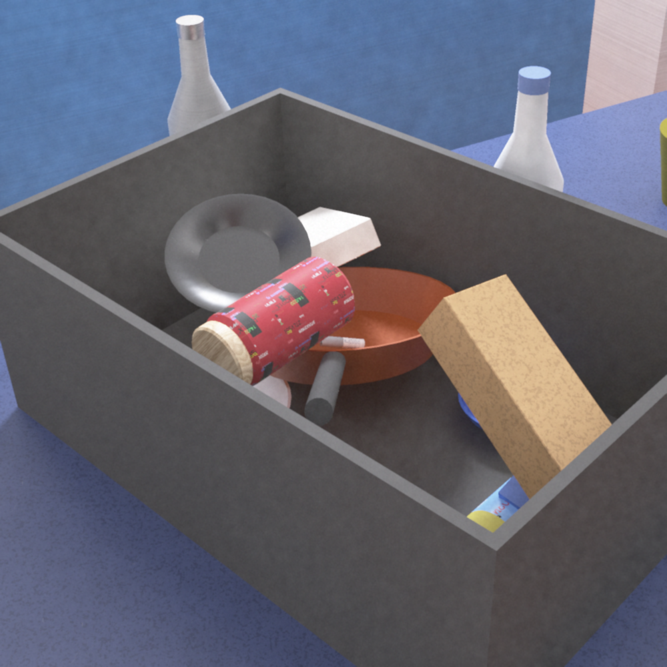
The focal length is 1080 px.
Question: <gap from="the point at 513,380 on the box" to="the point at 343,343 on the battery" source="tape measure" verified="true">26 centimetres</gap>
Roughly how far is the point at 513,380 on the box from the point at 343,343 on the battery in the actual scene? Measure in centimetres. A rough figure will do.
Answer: 26

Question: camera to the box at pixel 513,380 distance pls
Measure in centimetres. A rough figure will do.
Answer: 86

